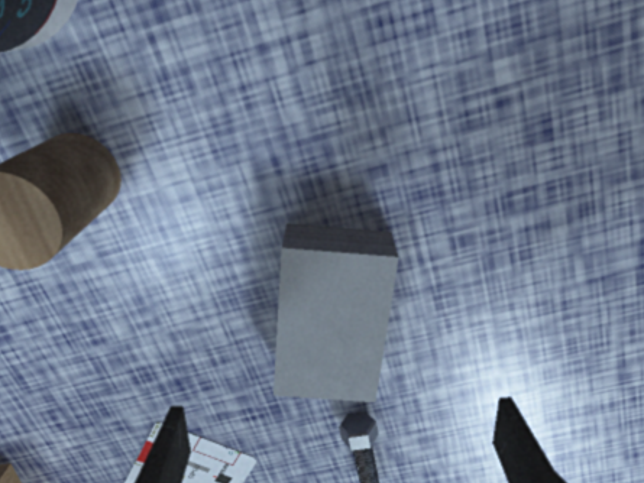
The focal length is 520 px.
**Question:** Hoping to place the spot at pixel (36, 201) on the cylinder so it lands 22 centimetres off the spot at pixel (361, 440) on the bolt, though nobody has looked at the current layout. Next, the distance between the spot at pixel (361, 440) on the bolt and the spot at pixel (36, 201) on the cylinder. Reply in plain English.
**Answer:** Just about 17 centimetres.

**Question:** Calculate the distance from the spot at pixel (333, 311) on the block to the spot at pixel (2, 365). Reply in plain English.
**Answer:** Around 16 centimetres, point to point.

